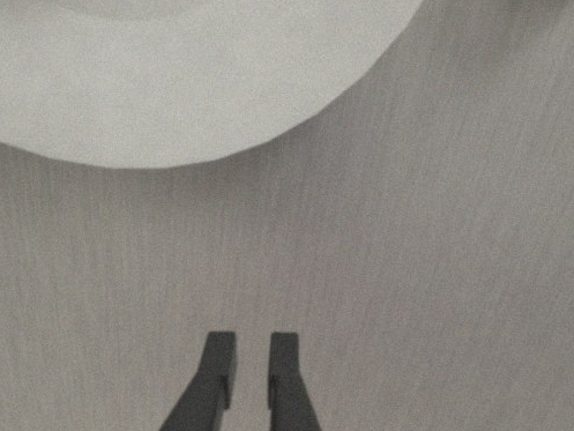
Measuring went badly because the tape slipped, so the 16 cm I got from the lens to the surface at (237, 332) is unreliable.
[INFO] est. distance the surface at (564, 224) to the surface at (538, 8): 9.9 cm
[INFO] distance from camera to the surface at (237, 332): 21.1 cm
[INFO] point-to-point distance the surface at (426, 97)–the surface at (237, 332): 14.7 cm
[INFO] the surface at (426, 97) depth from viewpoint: 16.4 cm
